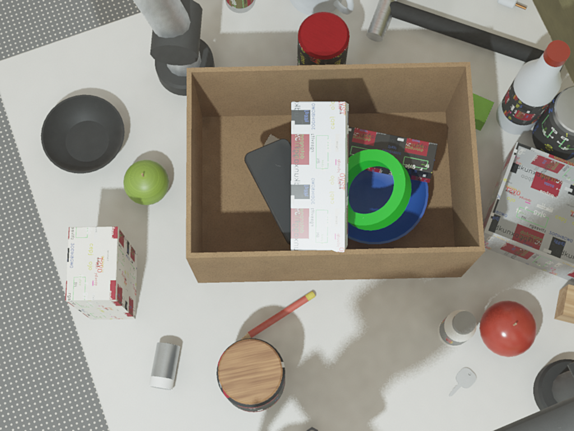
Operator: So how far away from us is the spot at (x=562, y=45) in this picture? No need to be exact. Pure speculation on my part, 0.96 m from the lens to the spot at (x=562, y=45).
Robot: The camera is 1.2 m from the spot at (x=562, y=45).
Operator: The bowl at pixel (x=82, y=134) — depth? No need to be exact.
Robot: Its depth is about 1.41 m.
